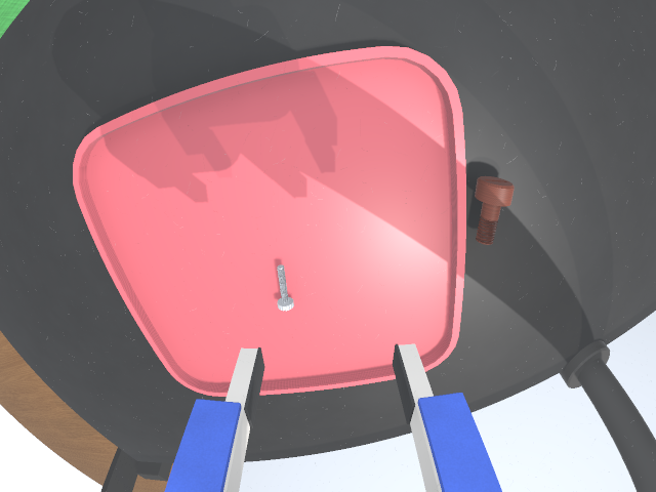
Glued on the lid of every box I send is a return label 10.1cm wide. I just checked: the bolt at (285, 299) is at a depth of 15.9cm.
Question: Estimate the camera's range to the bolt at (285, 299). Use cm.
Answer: 15.9

